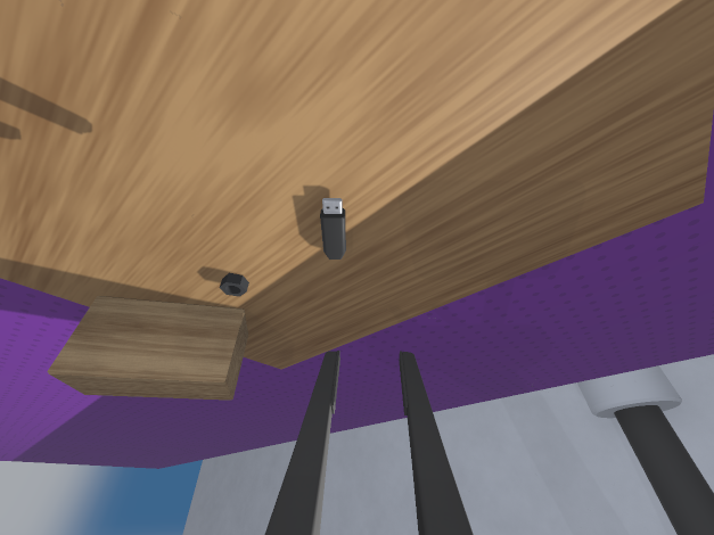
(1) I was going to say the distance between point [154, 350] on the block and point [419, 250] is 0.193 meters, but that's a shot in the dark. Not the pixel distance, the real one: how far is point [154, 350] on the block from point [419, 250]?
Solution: 0.159 meters
